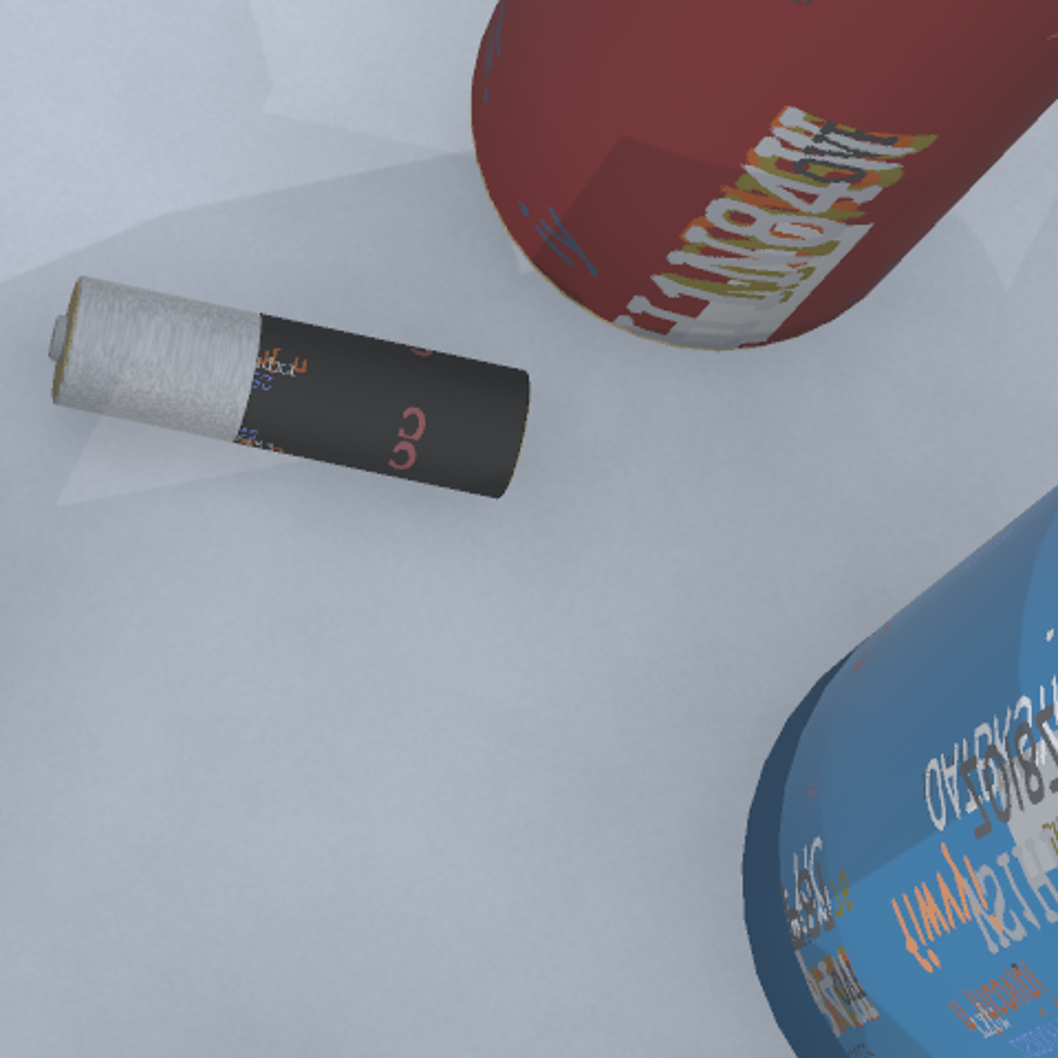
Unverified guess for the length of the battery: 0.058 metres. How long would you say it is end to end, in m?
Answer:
Roughly 0.051 metres
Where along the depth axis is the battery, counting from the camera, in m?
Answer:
Roughly 0.51 metres
